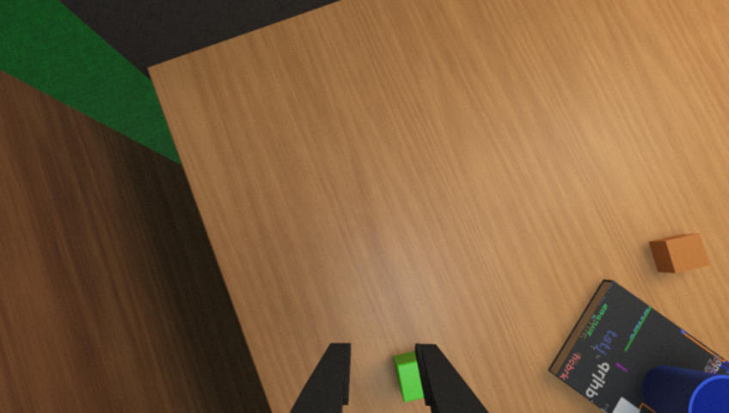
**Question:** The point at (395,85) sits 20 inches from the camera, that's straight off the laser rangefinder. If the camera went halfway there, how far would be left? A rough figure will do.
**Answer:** 10 inches

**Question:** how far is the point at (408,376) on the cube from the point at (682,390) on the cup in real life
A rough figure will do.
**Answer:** about 11 inches

